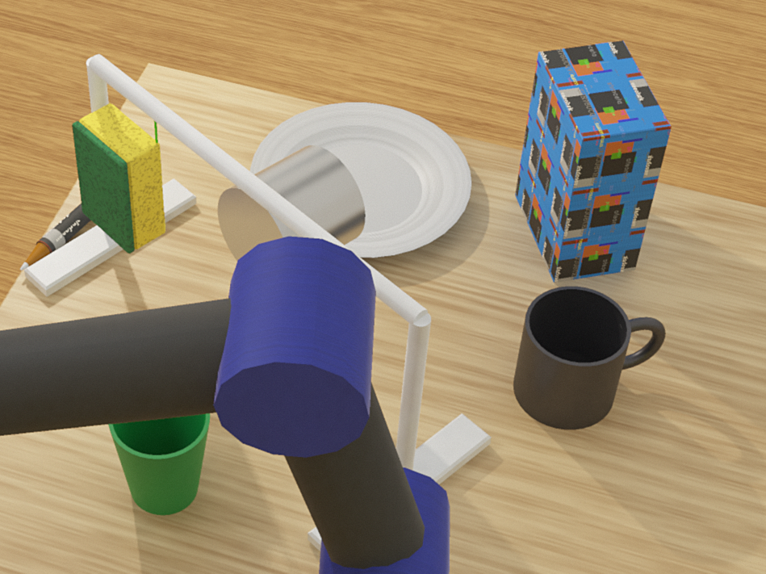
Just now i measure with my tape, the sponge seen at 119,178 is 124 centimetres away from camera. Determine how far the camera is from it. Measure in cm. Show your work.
Depth: about 124.0 cm (as stated)
So the depth is 124.0 cm.
